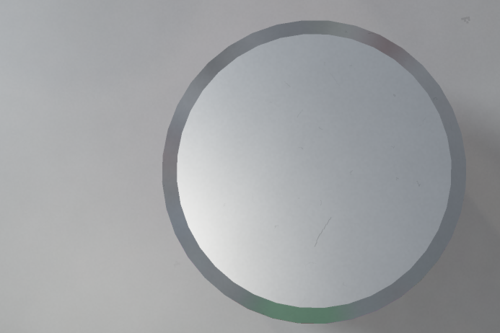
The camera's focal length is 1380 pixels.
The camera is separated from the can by 33.2cm.
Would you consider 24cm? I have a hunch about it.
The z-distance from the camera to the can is 33.2cm.
